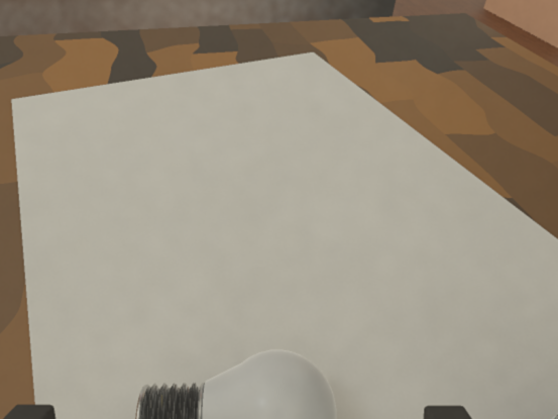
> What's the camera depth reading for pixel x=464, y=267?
Roughly 18.7 centimetres.
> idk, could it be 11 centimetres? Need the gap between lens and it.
Roughly 18.7 centimetres.
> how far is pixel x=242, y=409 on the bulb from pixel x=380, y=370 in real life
Roughly 6 centimetres.
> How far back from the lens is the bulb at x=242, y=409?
Roughly 10.9 centimetres.
